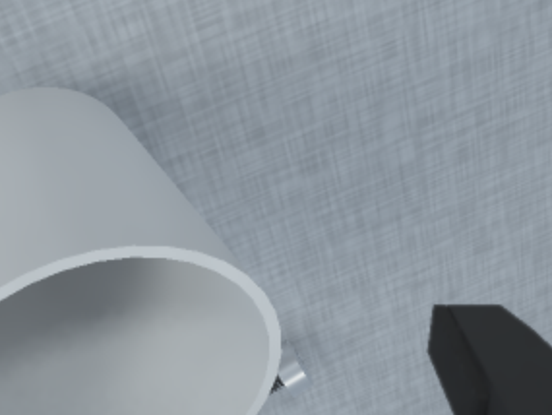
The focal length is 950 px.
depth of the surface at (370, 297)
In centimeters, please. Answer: 36.7 cm.
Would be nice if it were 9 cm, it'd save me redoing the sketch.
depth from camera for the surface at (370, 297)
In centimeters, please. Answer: 36.7 cm.
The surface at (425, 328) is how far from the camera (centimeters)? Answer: 39.2 cm.
